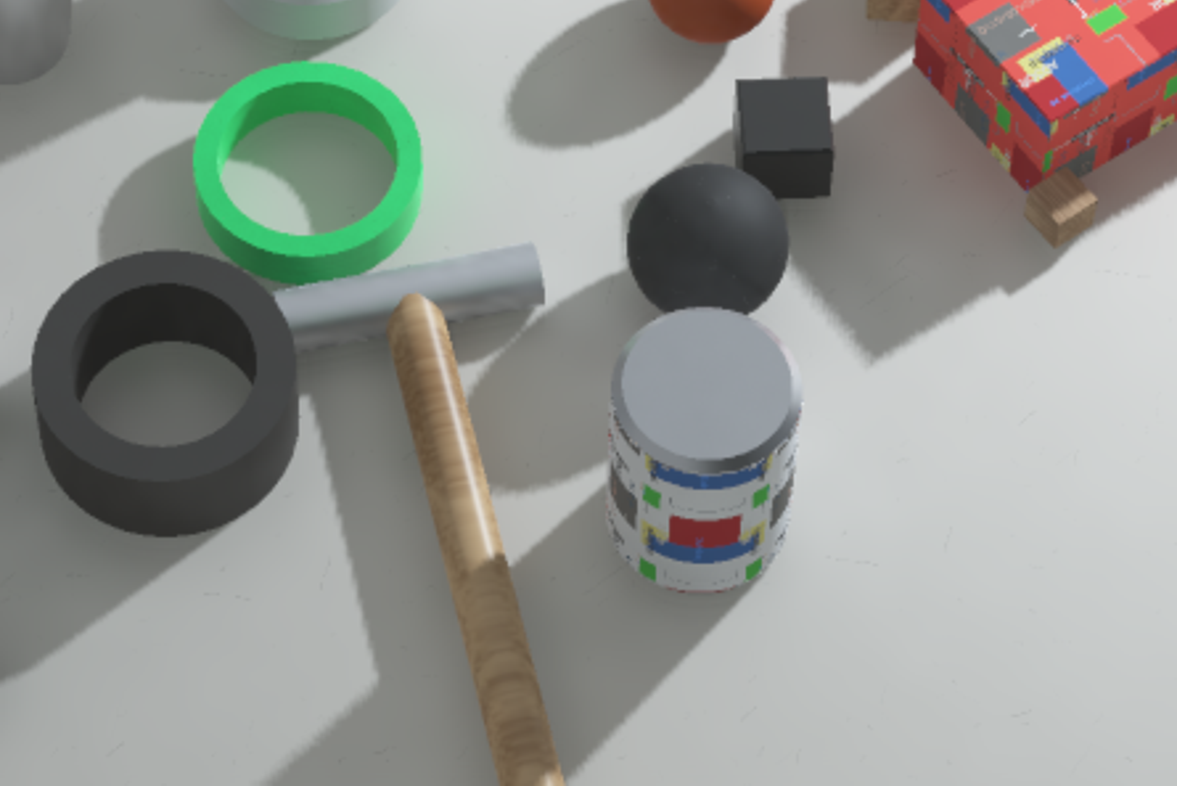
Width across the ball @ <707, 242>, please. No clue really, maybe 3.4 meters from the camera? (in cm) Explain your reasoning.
Depth ≈ 210.5 cm
Endpoints: (628, 239), (789, 239)
Apparent span = 789 - 628 = 161 px
Focal length ≈ 5160 px
Actual span = depth · apparent span / focal length = 210.5 · 161 / 5160 = 6.6 cm
